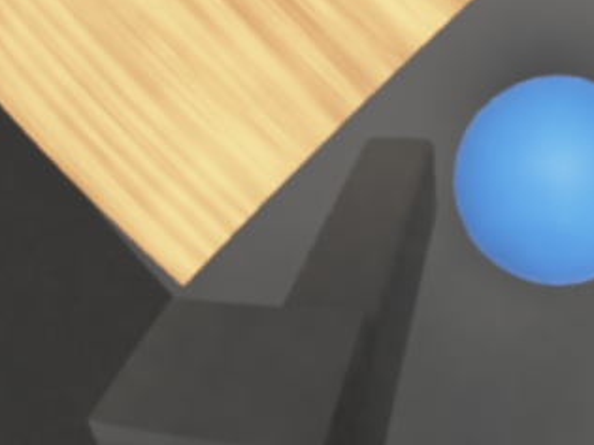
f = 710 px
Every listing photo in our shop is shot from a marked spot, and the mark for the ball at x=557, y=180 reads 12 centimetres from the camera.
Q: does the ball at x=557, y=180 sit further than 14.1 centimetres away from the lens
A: No.
